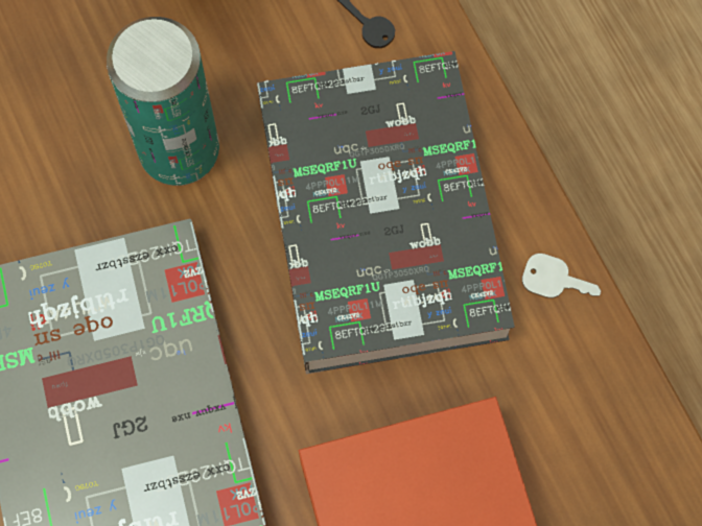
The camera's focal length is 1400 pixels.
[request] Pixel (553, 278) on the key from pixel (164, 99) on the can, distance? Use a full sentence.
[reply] Measured in 3D, the distance from pixel (553, 278) on the key to pixel (164, 99) on the can is 272 millimeters.
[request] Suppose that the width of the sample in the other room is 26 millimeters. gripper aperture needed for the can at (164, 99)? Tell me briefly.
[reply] In reality, the can at (164, 99) is 52 millimeters wide.
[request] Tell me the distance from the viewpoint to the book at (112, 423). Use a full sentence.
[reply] The z-distance from the camera to the book at (112, 423) is 833 millimeters.
